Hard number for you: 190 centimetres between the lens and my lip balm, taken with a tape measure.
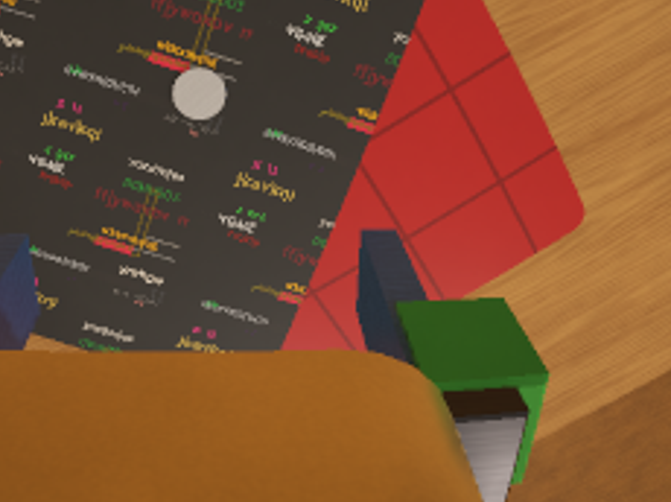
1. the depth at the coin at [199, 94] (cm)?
Depth: 27.7 centimetres.
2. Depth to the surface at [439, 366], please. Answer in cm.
About 9.1 centimetres from the camera.
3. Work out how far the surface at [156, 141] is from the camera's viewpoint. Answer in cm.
The depth is 28.6 centimetres.
